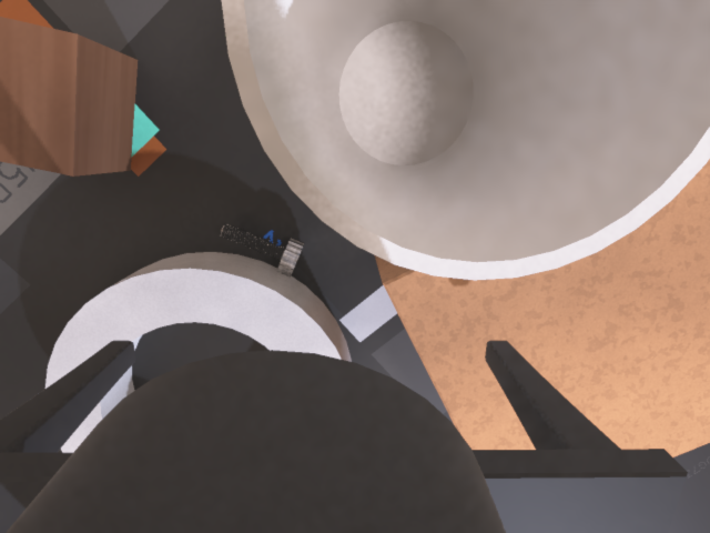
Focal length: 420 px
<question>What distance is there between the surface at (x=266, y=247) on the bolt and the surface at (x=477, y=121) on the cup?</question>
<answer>roughly 8.7 centimetres</answer>
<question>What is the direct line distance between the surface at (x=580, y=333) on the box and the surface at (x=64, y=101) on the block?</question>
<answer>roughly 17.1 centimetres</answer>
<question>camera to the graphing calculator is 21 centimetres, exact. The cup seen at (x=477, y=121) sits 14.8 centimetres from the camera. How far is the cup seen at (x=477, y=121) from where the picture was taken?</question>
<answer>14.8 centimetres</answer>
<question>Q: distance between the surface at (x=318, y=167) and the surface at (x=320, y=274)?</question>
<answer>roughly 10.2 centimetres</answer>
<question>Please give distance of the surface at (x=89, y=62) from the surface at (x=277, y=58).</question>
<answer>roughly 8.7 centimetres</answer>
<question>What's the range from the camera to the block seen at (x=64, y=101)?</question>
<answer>roughly 12.3 centimetres</answer>
